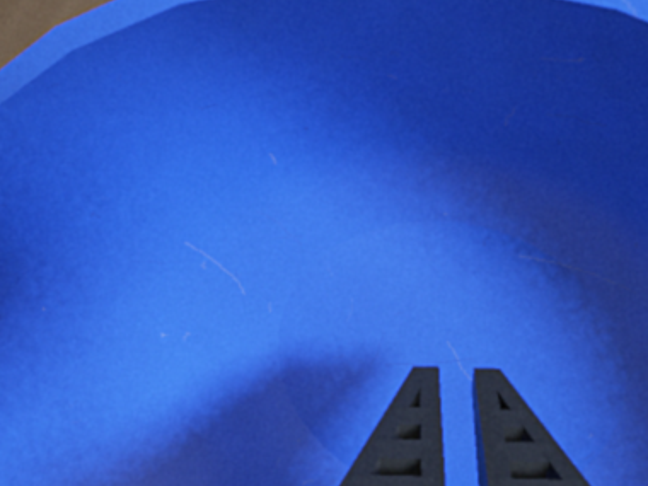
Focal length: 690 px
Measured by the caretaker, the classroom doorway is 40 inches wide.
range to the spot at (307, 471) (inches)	7
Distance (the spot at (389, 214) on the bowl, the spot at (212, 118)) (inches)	1.6
